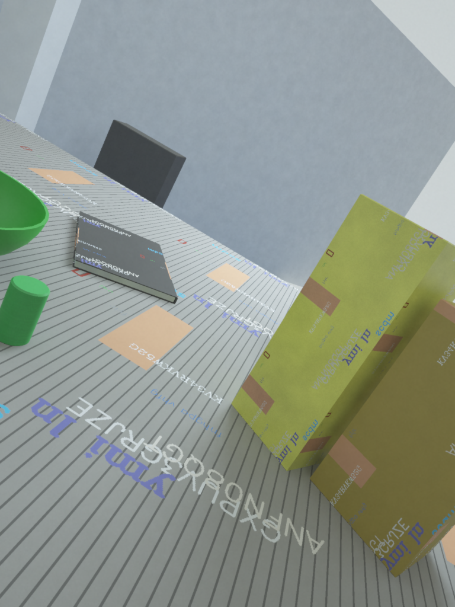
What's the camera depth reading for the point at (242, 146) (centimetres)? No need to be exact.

Approximately 404 centimetres.

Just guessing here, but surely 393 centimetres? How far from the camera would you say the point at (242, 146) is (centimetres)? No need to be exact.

Approximately 404 centimetres.

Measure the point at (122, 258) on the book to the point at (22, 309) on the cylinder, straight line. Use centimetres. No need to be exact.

Approximately 25 centimetres.

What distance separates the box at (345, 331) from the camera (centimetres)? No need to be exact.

Approximately 34 centimetres.

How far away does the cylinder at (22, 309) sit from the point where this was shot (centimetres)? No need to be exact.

Approximately 32 centimetres.

